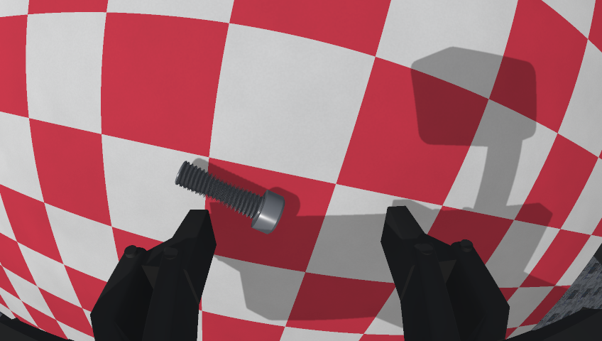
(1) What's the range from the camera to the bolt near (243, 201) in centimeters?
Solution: 10.4 centimetres
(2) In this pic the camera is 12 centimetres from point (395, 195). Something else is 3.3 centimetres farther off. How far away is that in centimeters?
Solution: 15.3 centimetres
